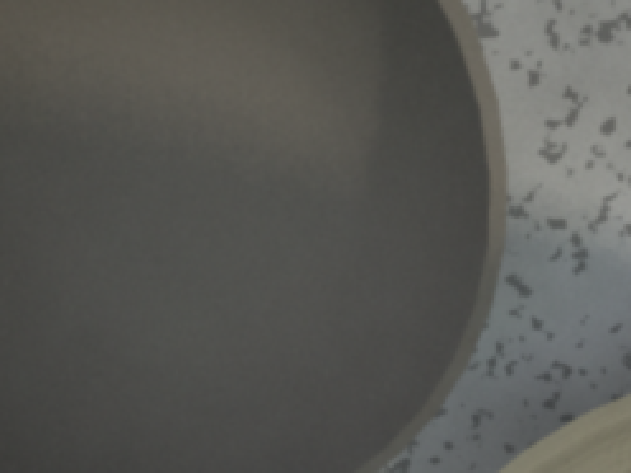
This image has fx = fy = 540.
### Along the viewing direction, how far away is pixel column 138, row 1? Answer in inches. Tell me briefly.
I'd estimate 4.9 inches.

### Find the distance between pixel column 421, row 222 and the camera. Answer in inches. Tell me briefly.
Its depth is about 4.5 inches.

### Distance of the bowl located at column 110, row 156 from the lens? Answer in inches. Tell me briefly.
Roughly 5.4 inches from the viewpoint.

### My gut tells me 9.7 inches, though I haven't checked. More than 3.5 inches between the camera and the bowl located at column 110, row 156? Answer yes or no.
Yes

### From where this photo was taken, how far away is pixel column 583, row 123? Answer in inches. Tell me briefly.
5 inches, roughly.

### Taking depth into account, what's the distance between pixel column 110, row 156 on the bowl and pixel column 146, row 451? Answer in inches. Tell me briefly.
Just about 2.8 inches.

